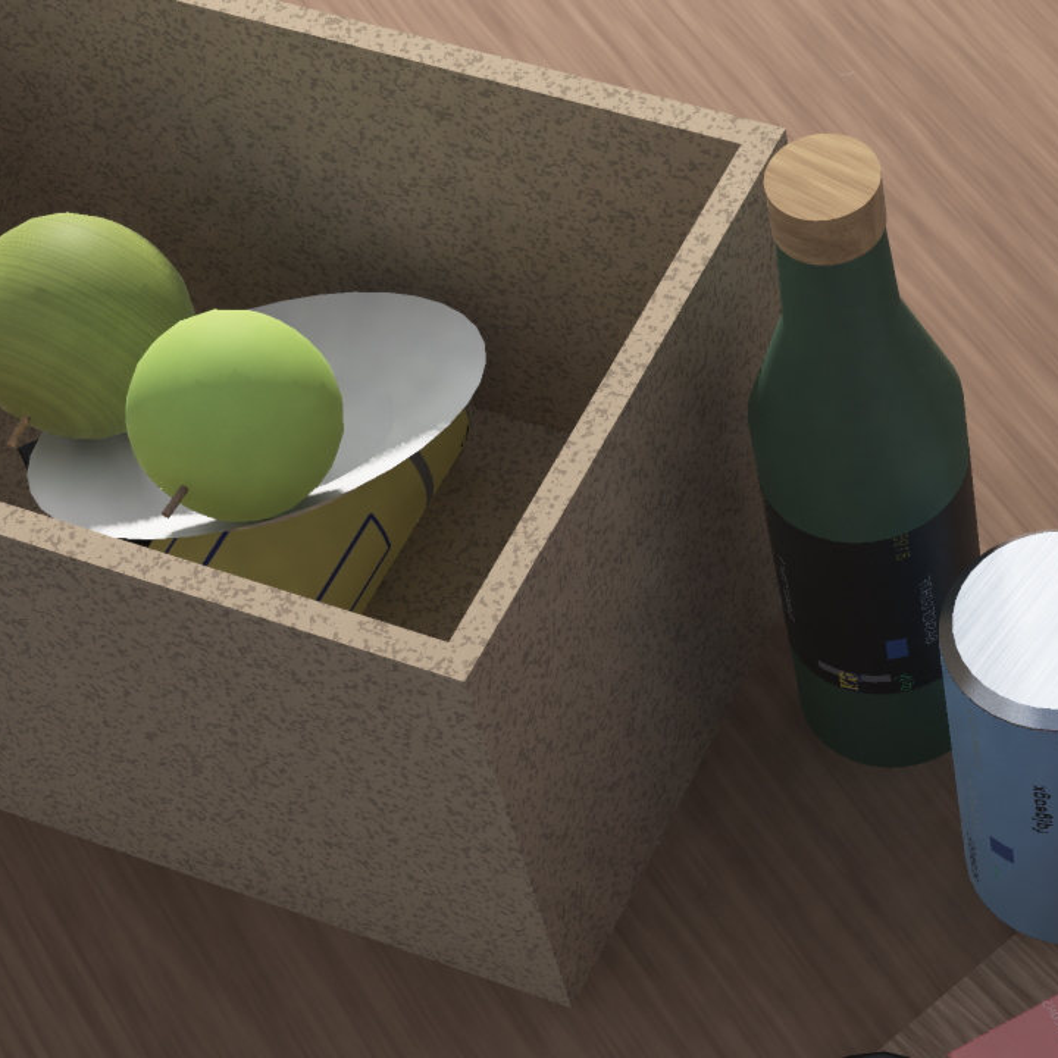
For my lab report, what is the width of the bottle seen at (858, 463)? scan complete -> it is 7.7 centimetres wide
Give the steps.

Physical size = 7.7 cm (given)
There's nothing to calculate: the width is 7.7 cm.
